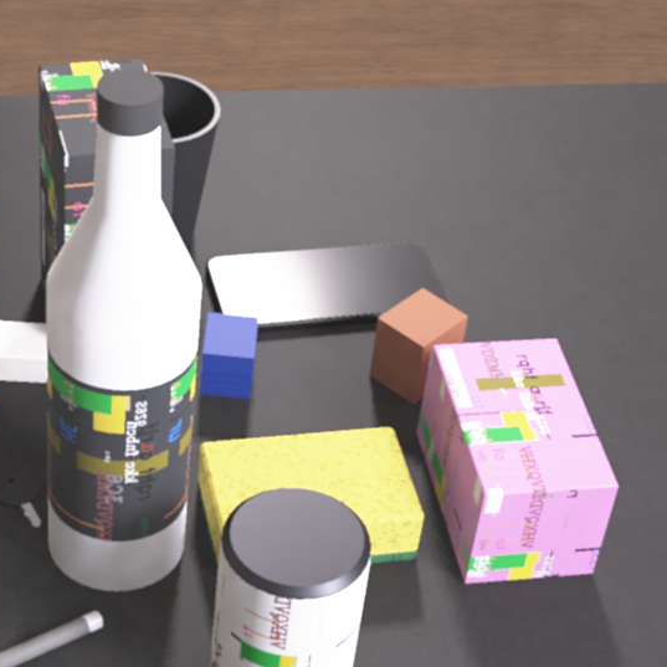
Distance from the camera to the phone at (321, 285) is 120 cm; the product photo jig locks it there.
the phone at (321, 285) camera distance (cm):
120
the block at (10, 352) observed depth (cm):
110.2
